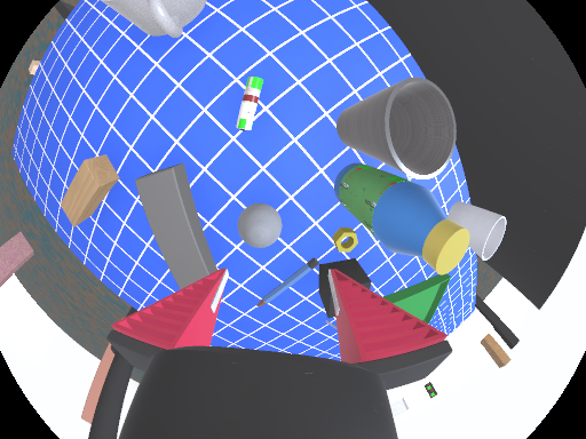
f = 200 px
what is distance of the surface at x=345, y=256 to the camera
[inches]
9.7 in
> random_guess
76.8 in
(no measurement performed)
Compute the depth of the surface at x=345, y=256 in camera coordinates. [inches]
9.7 in
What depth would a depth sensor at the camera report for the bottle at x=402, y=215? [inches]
4.3 in
